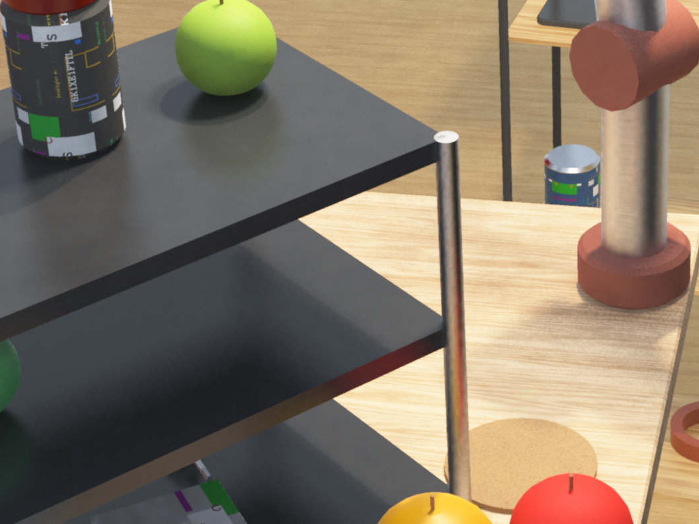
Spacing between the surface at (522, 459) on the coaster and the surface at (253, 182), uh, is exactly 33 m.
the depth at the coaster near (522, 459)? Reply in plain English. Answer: Its depth is about 159 cm.
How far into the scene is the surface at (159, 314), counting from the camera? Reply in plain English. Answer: Looks like 150 cm.
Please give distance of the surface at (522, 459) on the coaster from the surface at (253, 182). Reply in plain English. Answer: I think there's been a mix-up: it looks like 33 cm, not 33 m.
